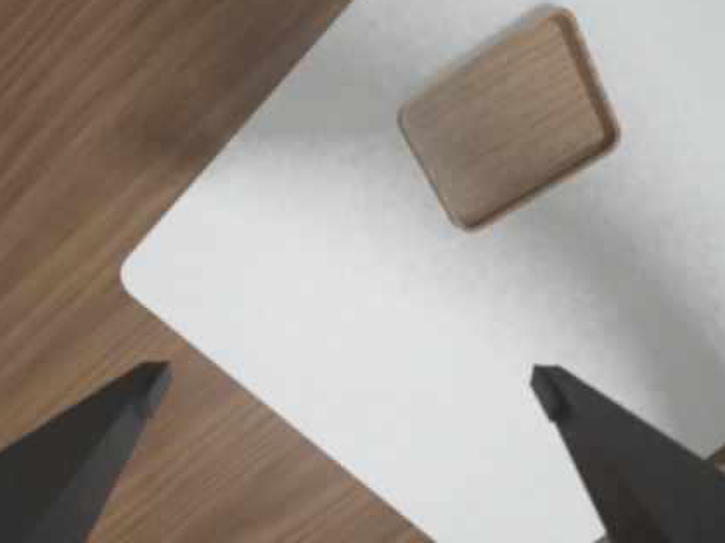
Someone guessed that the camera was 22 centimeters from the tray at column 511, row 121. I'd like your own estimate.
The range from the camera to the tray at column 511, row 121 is 24.7 centimeters.
